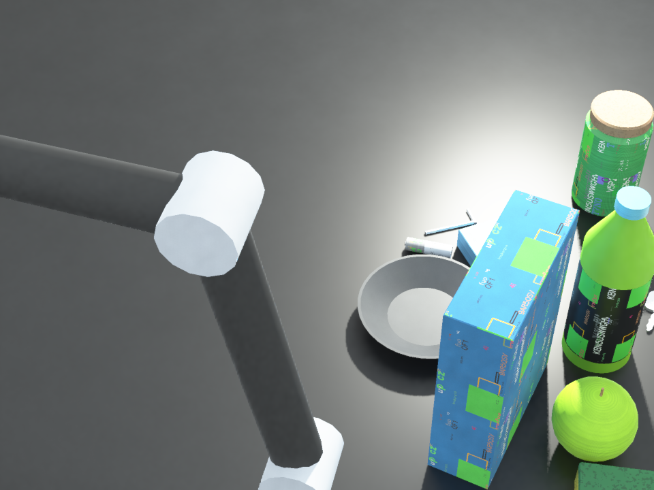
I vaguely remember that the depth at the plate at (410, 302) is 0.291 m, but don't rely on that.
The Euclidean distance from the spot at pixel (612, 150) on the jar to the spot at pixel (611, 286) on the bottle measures 0.219 m.
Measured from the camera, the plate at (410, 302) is 1.236 m away.
